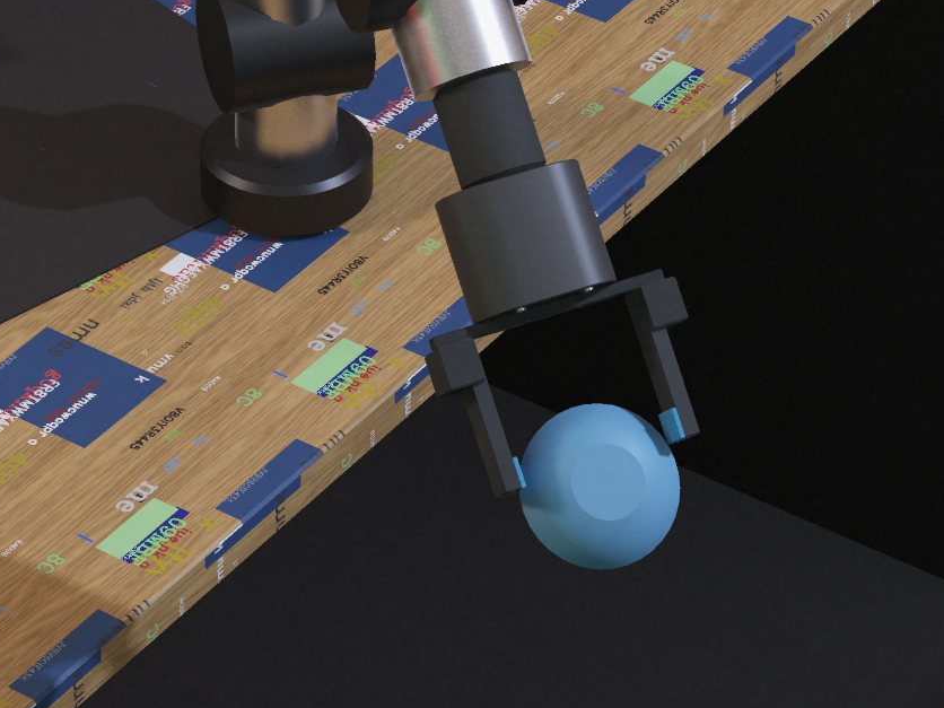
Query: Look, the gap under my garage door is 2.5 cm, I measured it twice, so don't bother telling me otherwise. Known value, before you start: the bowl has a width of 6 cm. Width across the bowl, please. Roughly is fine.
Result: 6 cm
